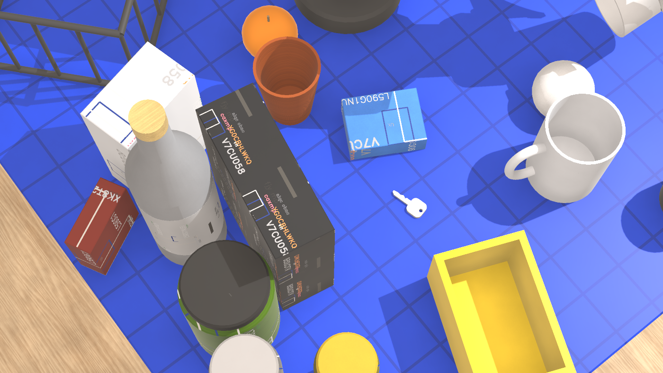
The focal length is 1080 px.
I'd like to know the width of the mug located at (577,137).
80 mm
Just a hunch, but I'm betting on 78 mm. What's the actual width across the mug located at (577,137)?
80 mm
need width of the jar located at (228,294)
88 mm
